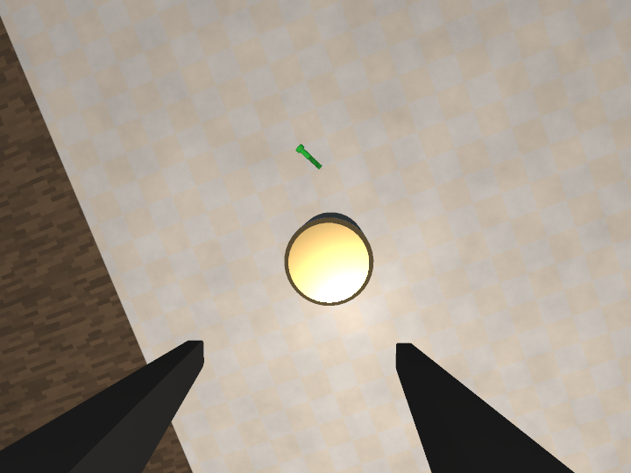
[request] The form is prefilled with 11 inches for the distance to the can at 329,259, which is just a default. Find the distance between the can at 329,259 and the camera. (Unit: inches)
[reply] 12.5
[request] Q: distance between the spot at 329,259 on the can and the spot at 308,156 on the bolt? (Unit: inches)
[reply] 5.5
